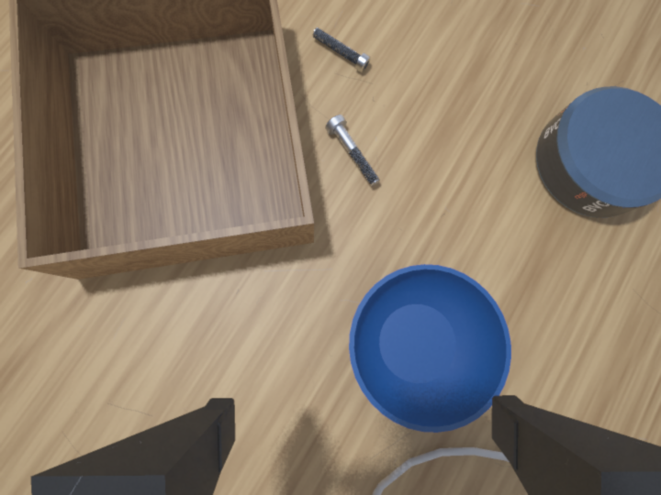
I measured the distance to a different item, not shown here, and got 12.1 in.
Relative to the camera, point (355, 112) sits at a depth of 11.9 in.
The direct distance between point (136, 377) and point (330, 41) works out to 10.5 in.
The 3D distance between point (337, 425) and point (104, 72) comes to 11.6 in.
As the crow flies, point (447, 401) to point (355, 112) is 8.1 in.
